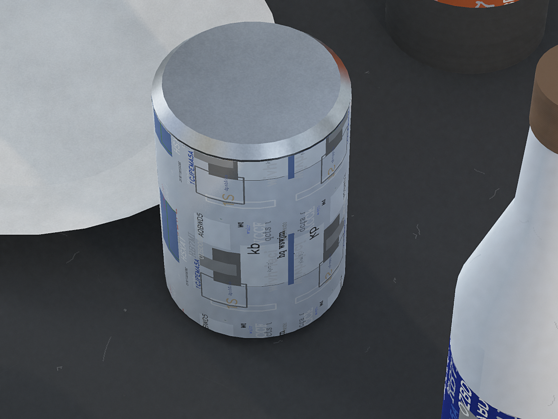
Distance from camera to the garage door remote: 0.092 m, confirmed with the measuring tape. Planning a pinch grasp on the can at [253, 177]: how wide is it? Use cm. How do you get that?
Distance ~ 67.1 cm
Endpoints: (157, 180), (348, 180)
Size in pixels = 348 - 157 = 191 px
Focal length ~ 1770 px
True size = distance * size in pixels / focal length = 67.1 * 191 / 1770 = 7.2 cm
